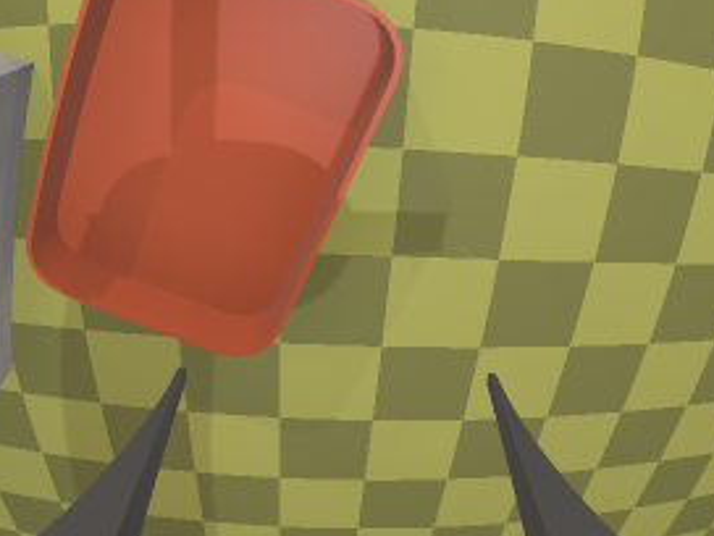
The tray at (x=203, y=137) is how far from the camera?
Around 24.7 cm
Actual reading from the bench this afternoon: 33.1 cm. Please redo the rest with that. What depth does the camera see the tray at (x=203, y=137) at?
33.1 cm
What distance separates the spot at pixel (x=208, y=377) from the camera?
Around 42.1 cm
